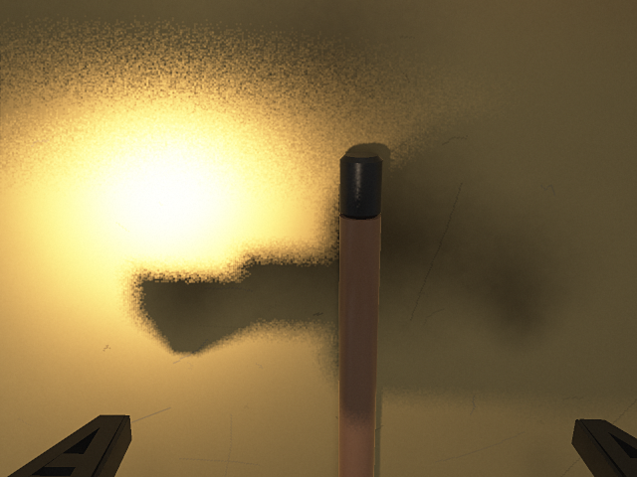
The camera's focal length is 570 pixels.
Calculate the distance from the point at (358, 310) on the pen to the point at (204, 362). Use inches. Approx. 1.7 inches.
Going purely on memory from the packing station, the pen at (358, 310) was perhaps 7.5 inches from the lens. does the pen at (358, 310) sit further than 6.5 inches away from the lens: No.
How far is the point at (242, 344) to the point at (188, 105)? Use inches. Approx. 2.2 inches.
